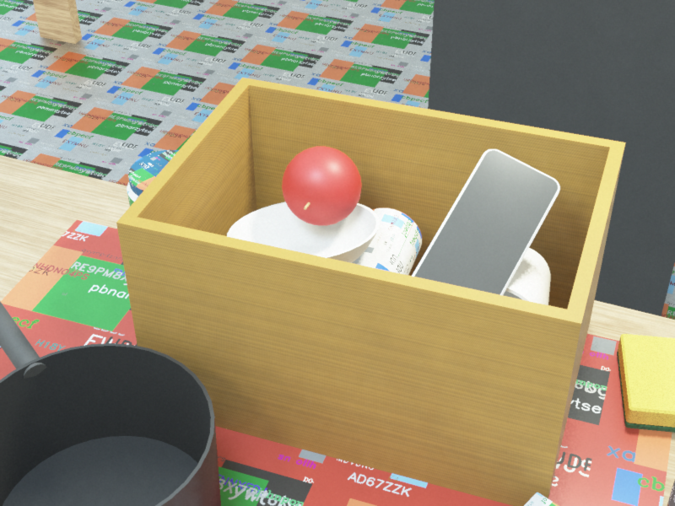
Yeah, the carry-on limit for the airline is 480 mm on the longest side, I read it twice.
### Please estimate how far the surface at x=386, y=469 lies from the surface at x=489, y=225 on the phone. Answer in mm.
235

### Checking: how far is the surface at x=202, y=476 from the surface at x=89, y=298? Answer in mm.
382

